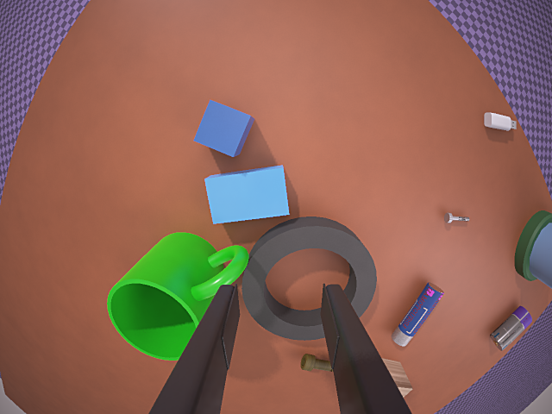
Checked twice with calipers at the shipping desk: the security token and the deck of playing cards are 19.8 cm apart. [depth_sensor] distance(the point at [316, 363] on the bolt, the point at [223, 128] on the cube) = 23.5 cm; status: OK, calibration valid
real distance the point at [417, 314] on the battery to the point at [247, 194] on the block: 19.5 cm.
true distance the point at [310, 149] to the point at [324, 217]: 5.5 cm.
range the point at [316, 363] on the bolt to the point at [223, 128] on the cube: 23.5 cm.
